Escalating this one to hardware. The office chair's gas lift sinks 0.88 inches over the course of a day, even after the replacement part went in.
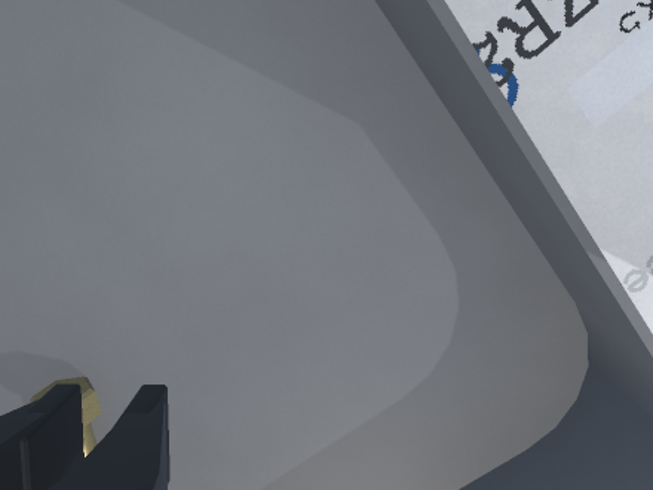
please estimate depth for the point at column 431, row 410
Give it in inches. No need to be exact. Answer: 7 inches
